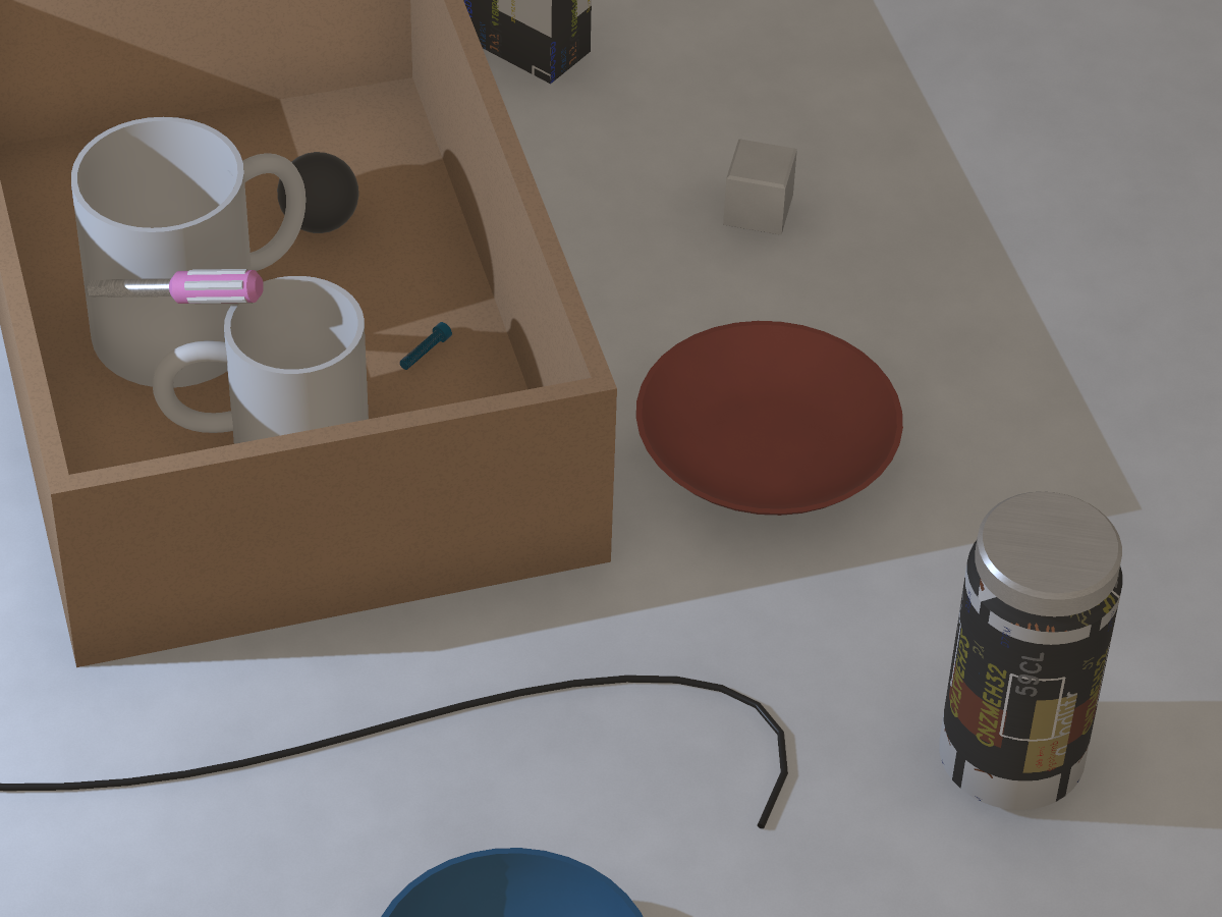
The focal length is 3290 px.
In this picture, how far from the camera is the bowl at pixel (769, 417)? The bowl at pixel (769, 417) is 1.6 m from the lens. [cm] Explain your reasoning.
Distance from the camera = 160.0 cm (as stated)
Answer: 160.0 cm
